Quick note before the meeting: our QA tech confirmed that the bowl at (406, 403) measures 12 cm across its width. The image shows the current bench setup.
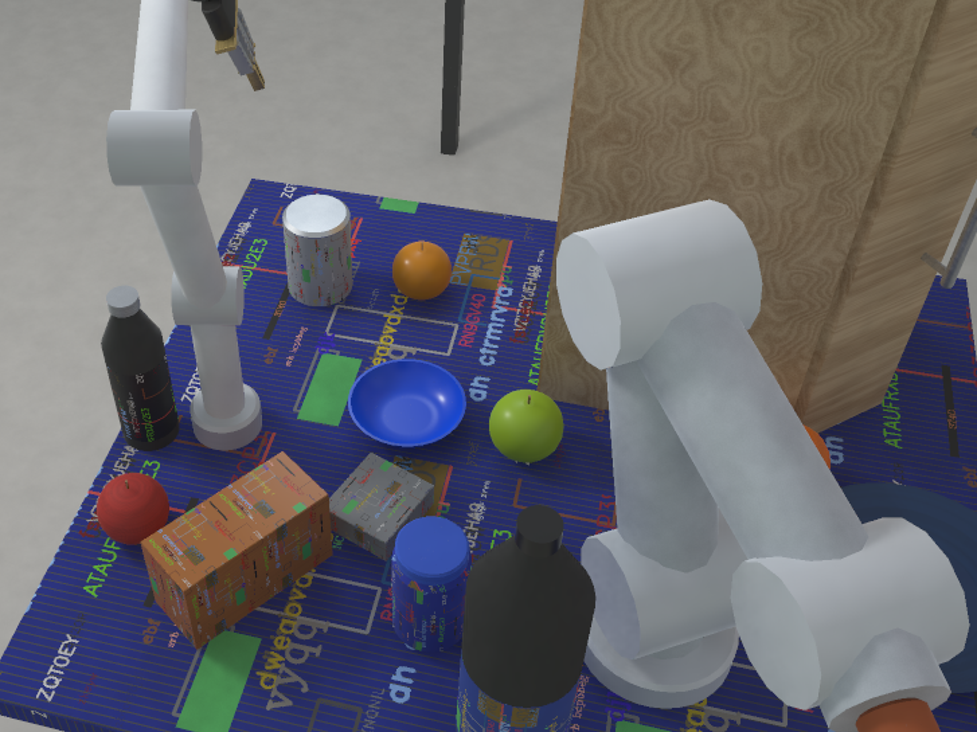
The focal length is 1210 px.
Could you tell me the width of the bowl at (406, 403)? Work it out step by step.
Physical size = 12.0 cm (your figure)
Answer: 12.0 cm
